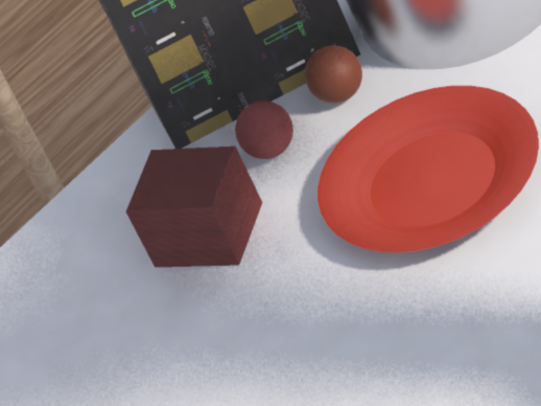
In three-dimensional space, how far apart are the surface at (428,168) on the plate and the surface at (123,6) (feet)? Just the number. 0.8
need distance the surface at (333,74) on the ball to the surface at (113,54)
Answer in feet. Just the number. 4.3
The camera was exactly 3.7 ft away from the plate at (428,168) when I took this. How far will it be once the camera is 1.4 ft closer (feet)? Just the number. 2.3
